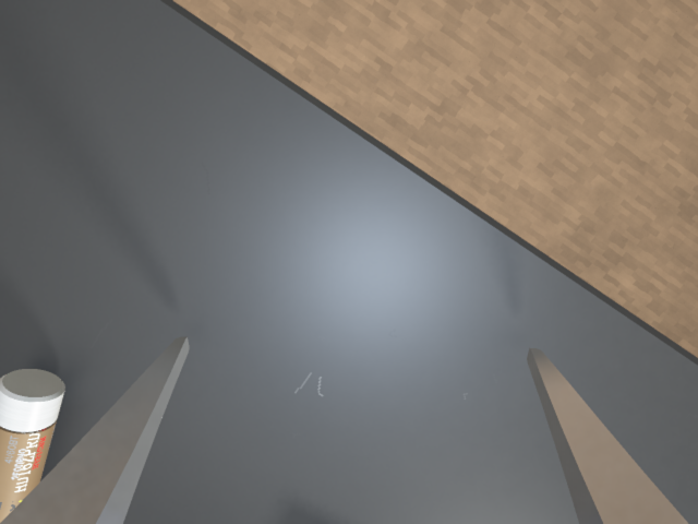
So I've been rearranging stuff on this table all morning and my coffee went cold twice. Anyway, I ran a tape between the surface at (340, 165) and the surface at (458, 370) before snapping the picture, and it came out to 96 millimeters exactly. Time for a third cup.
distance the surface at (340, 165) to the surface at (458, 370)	96 millimeters.
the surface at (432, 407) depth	225 millimeters.
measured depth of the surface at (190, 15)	195 millimeters.
